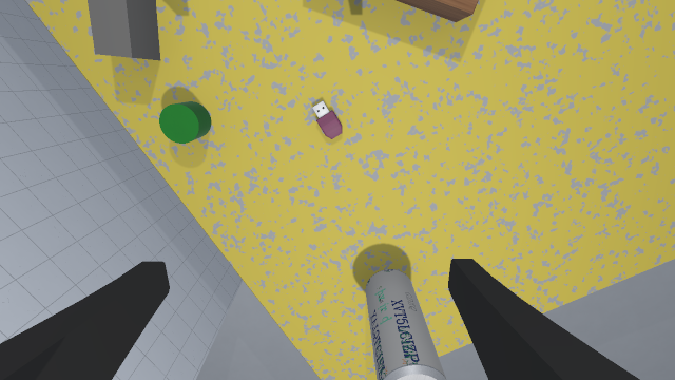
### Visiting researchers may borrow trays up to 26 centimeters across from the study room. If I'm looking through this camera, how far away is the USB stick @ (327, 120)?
Roughly 29.8 centimeters.

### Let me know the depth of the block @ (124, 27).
Roughly 24.2 centimeters.

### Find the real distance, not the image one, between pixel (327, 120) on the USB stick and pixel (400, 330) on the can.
Roughly 19.4 centimeters.

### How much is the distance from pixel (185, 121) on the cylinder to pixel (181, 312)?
Roughly 57.6 centimeters.

